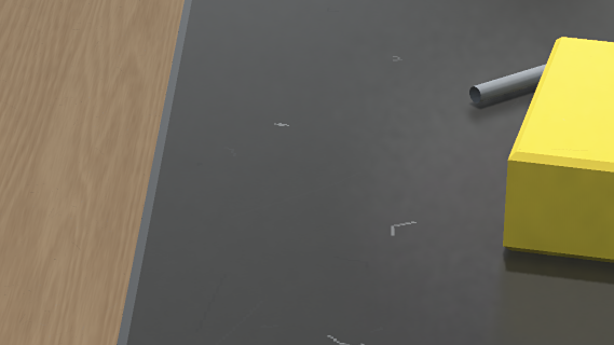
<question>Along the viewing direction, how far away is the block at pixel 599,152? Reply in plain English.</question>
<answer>The scene depth at the block at pixel 599,152 is 18.3 in.</answer>
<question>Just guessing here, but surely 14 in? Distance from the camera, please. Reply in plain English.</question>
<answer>The range from the camera to the block at pixel 599,152 is 18.3 in.</answer>
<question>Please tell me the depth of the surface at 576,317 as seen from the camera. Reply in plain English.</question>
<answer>In camera coordinates, the surface at 576,317 has a depth of 17.7 in.</answer>
